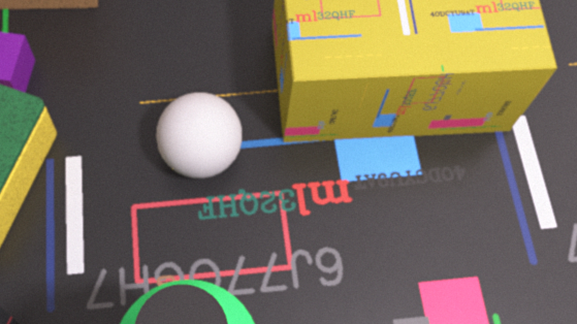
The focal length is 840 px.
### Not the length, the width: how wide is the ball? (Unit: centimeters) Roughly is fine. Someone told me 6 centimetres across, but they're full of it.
4 centimetres

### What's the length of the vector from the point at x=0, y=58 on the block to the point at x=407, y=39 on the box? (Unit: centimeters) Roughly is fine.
21 centimetres

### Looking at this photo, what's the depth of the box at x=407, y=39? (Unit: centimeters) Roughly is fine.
39 centimetres

